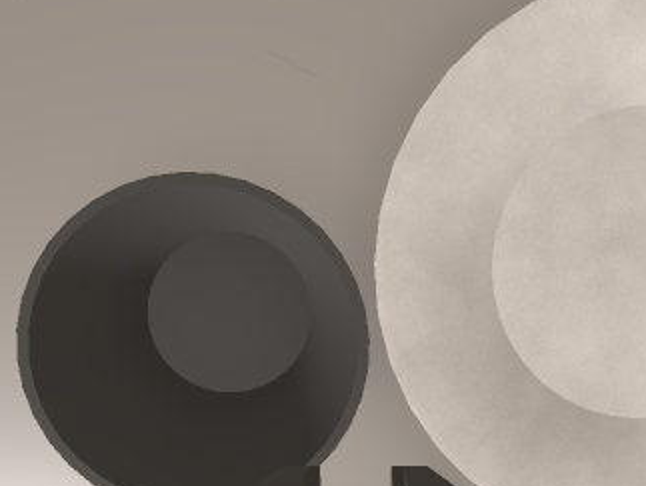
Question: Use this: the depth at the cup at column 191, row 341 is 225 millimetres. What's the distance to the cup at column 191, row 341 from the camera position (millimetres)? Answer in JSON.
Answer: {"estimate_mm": 225}

